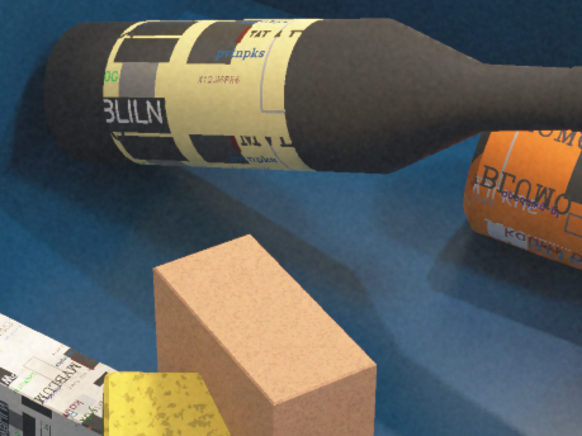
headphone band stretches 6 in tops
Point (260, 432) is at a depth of 28 in.
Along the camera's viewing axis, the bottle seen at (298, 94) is 34 in out.
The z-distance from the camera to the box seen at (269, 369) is 28 in.
